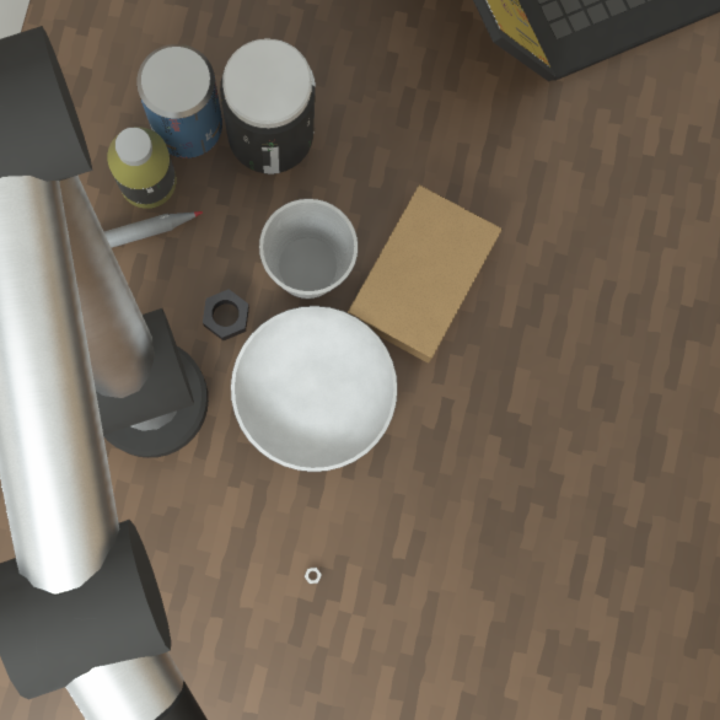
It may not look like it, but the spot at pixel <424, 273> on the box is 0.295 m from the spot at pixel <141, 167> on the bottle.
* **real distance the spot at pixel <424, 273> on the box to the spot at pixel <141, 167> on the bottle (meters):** 0.295
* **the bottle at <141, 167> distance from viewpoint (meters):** 1.232
